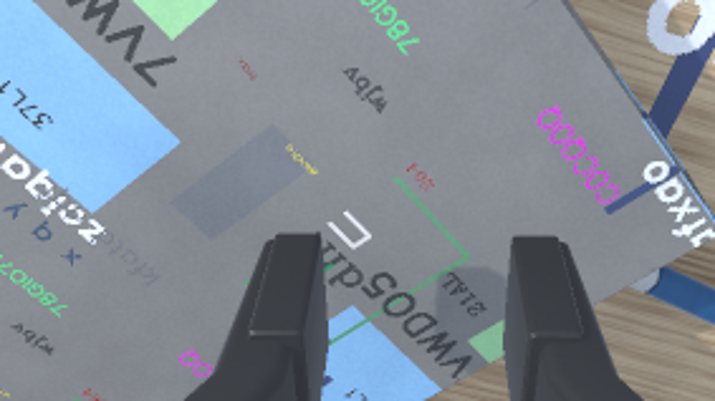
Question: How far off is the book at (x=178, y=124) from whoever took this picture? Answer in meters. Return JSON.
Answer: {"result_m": 0.141}

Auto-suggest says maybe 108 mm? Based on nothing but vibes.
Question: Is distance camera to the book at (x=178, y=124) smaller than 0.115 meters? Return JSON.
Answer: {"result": false}

